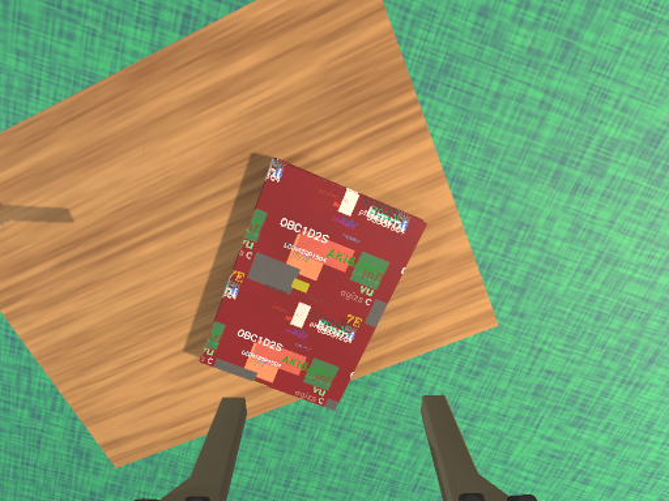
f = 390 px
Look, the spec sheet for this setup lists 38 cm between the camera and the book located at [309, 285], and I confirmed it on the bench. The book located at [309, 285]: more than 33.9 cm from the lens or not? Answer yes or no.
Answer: Yes
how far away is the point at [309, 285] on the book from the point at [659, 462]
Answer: Roughly 46.9 cm
